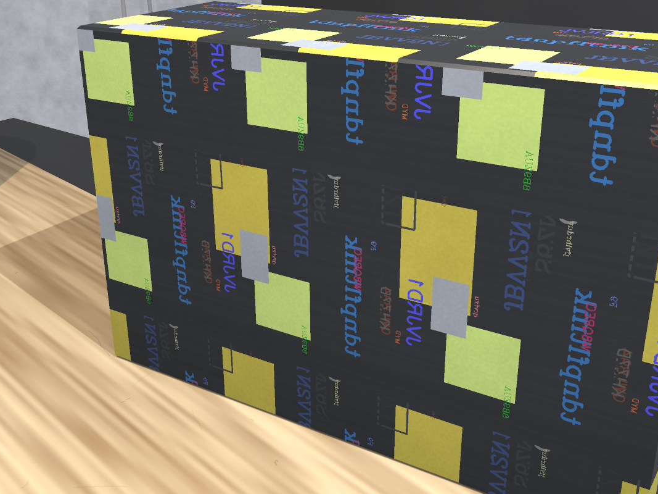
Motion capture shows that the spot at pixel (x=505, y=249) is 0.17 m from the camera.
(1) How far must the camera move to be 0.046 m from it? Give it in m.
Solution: 0.124
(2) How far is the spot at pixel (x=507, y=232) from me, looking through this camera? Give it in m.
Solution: 0.169
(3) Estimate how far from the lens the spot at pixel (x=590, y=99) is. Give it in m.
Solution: 0.151
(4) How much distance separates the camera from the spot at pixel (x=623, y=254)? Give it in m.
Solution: 0.158
